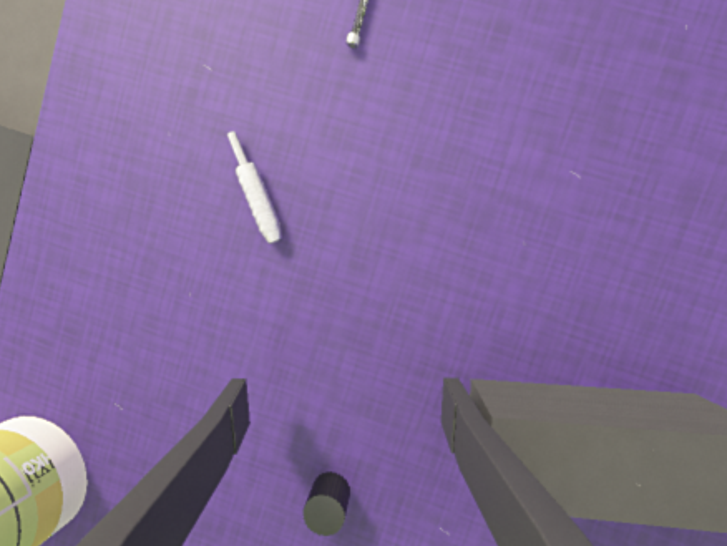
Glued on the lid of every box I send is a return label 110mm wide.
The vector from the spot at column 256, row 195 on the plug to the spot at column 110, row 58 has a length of 107mm.
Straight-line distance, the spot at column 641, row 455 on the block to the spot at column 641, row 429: 10mm.
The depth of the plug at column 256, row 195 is 180mm.
